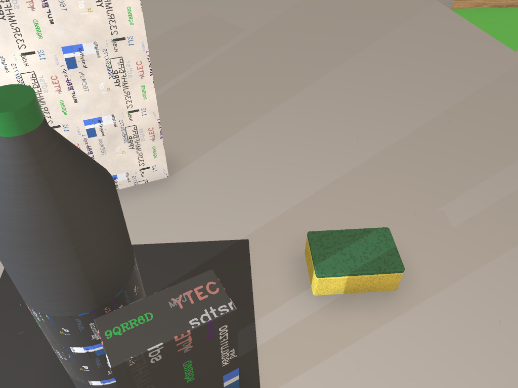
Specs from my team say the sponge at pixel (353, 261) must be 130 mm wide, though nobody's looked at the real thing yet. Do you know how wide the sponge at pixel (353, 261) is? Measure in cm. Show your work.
Depth ≈ 54.0 cm
Opposite edges: (352, 229), (356, 292)
Apparent span = √((356 - 352)² + (292 - 229)²) = 63 px
Focal length ≈ 460 px
Actual span = depth × apparent span / focal length = 54.0 × 63 / 460 = 7.4 cm
